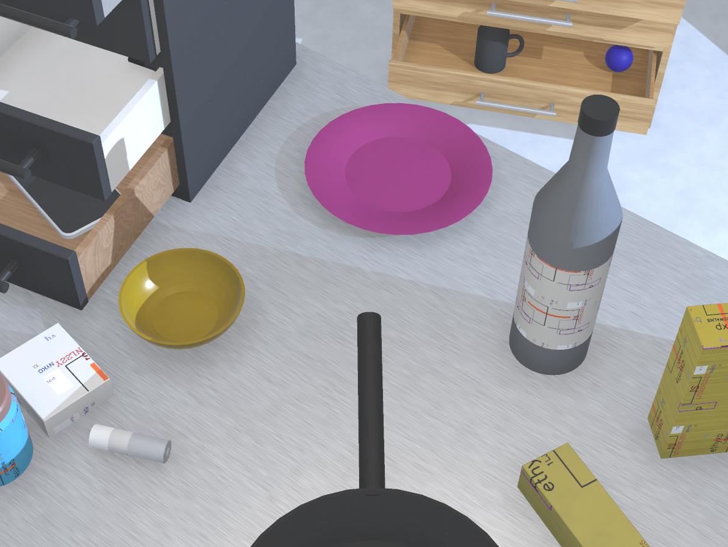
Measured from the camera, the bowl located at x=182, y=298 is 1.17 meters away.
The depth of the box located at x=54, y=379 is 1.075 meters.
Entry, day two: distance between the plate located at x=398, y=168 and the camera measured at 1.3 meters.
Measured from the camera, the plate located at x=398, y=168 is 1.3 meters away.
